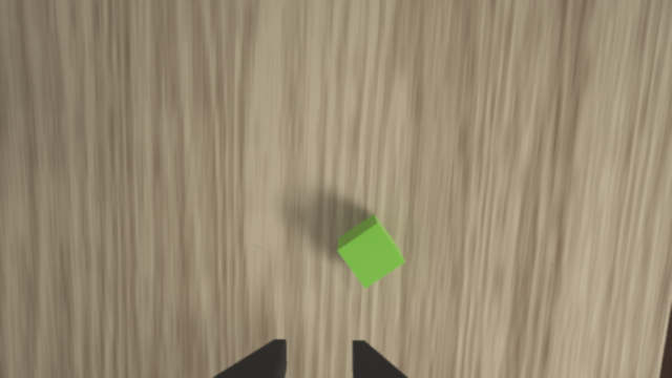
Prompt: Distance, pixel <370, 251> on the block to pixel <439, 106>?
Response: My estimate is 8.3 cm.

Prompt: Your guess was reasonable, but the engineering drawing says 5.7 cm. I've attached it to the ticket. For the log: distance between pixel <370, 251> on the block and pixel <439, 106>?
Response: I get 5.7 cm.

